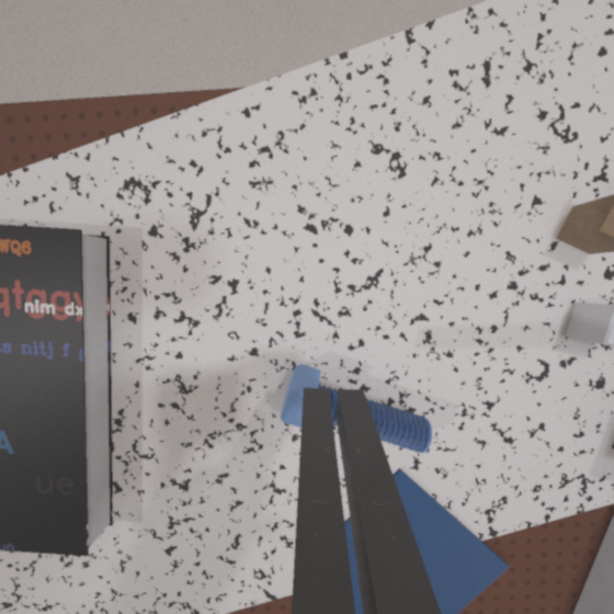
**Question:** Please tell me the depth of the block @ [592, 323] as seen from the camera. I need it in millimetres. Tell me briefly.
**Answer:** It's about 139 millimeters away.

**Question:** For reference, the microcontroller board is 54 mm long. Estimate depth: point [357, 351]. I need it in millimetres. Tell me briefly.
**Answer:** Depth: 155 millimeters.

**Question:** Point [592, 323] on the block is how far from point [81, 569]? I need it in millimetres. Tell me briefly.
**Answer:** It comes to 359 millimeters.

